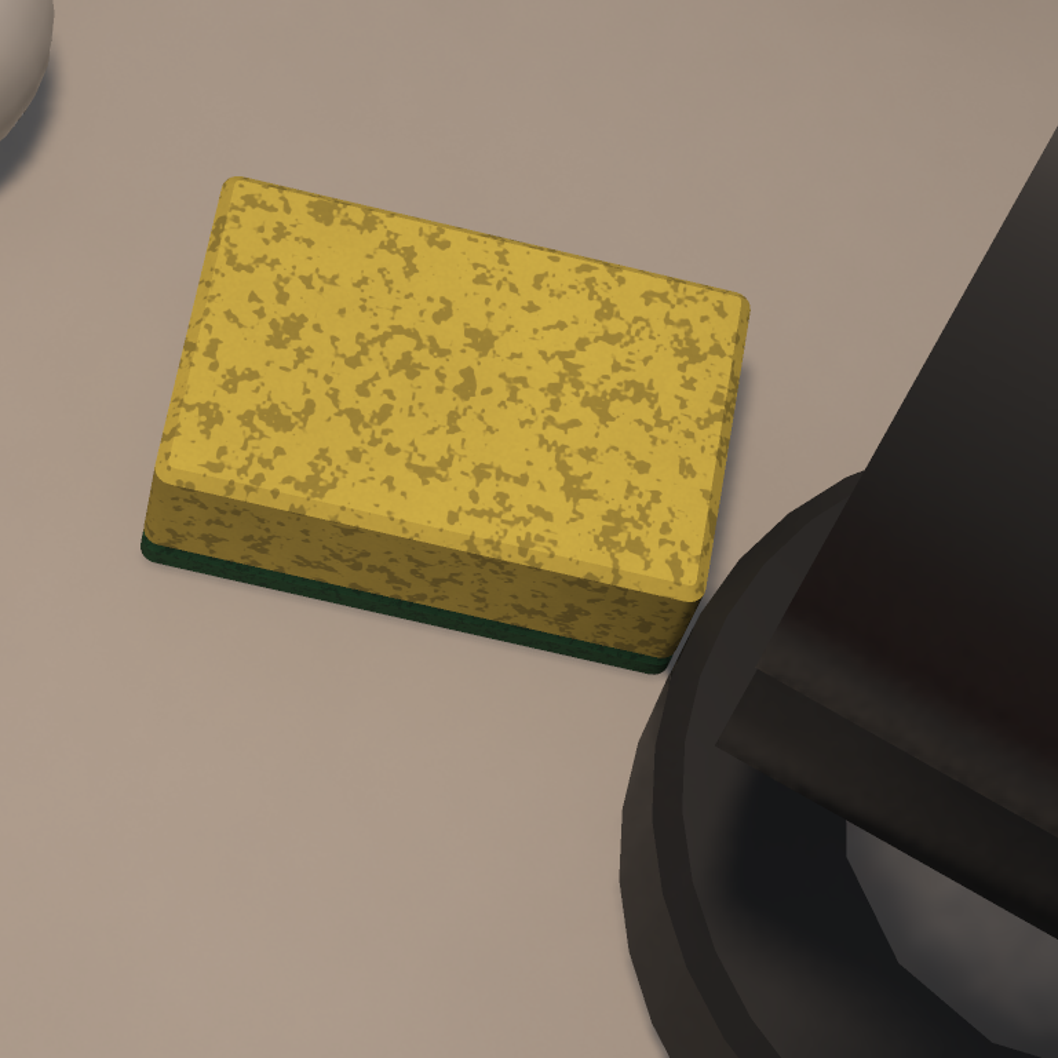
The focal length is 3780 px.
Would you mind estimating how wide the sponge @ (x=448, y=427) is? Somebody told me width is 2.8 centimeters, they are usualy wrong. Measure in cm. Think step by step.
Depth ≈ 61.4 cm
Endpoints: (179, 365), (720, 488)
Span in pixels = √((720 - 179)² + (488 - 365)²) = 555 px
Real span = depth × span in pixels / focal length = 61.4 × 555 / 3780 = 9.0 cm
